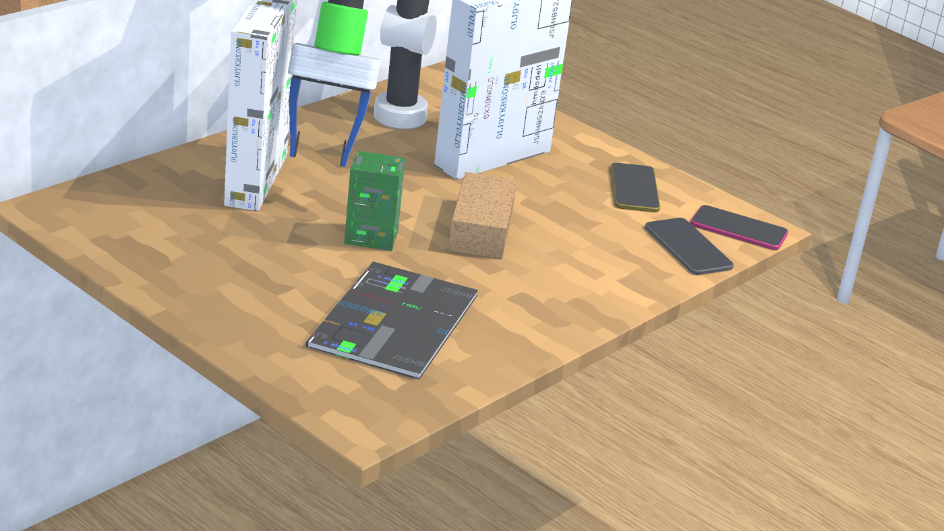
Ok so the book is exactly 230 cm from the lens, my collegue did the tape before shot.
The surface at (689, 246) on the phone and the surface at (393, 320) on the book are 53 cm apart.
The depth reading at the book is 230 cm.
